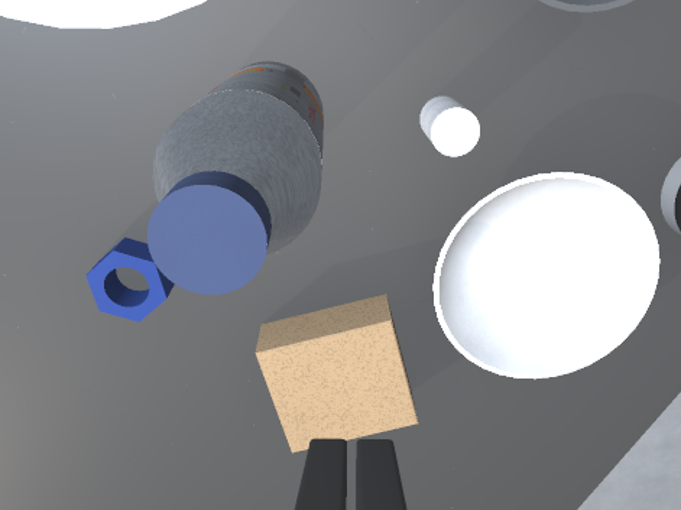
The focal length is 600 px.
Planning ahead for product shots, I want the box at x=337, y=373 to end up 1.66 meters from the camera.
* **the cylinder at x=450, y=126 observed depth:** 0.286 meters
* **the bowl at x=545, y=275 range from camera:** 0.355 meters
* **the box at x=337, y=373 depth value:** 0.344 meters
